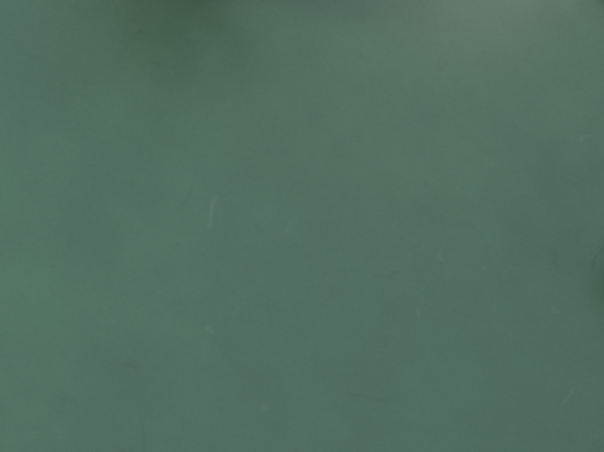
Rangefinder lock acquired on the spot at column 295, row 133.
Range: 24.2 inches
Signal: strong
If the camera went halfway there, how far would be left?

12.1 inches

